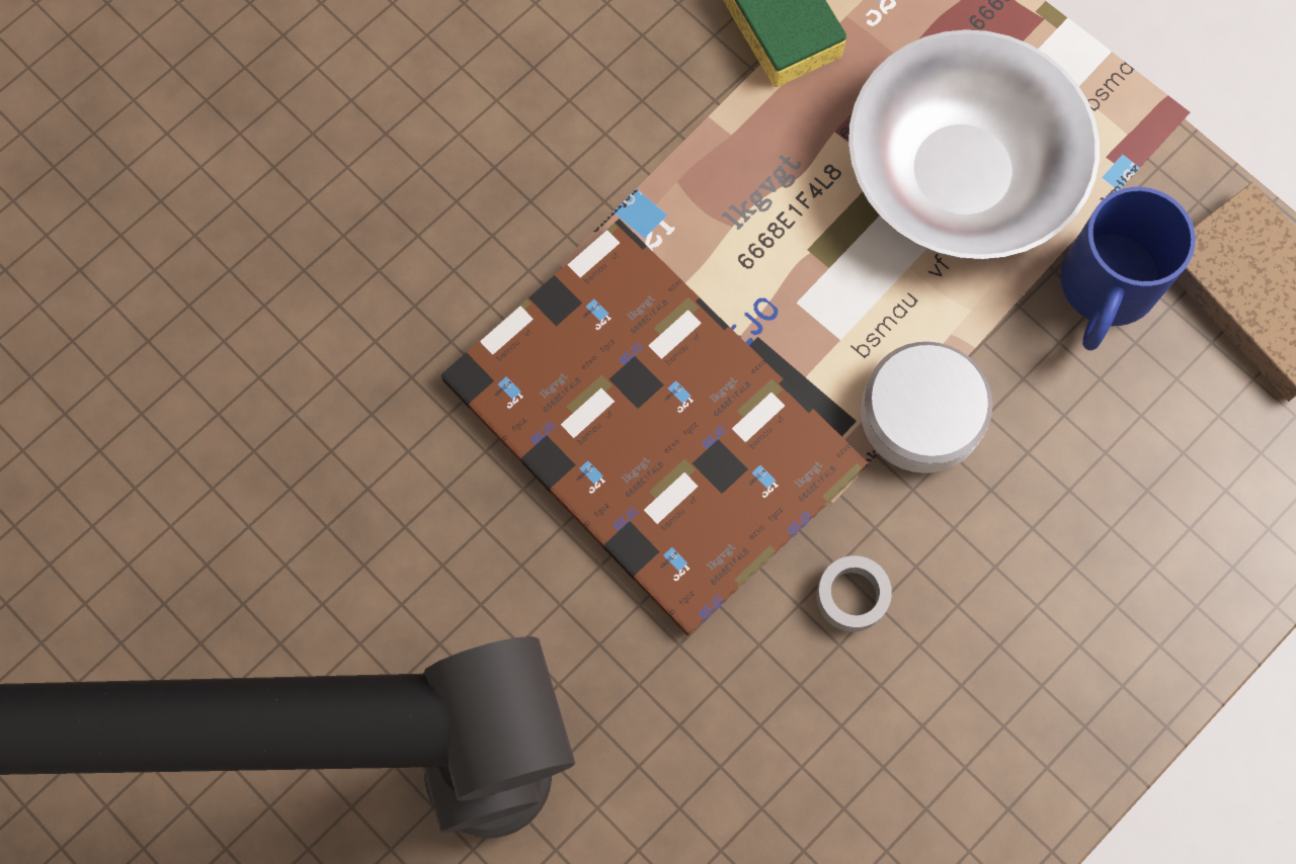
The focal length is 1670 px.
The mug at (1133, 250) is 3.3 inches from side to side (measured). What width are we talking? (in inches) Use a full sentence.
The width of the mug at (1133, 250) is 3.3 inches.

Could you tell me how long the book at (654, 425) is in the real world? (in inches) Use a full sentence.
The span of the book at (654, 425) along its longest direction is 11.8 inches.

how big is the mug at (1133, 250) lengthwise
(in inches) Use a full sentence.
The span of the mug at (1133, 250) along its longest direction is 4.7 inches.

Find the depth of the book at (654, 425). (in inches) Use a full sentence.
Along the camera's viewing axis, the book at (654, 425) is 54 inches out.

